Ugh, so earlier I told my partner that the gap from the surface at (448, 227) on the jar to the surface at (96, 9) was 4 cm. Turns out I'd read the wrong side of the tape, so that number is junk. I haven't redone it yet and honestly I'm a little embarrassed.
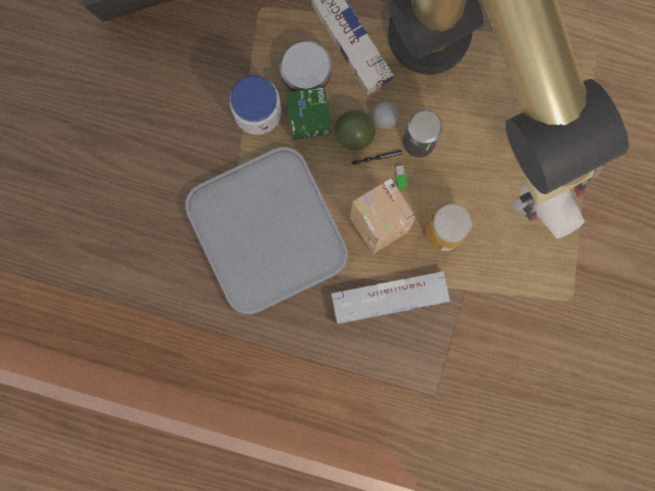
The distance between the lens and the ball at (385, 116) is 188 cm.
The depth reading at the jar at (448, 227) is 177 cm.
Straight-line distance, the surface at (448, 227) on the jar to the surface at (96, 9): 63 cm.
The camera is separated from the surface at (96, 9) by 179 cm.
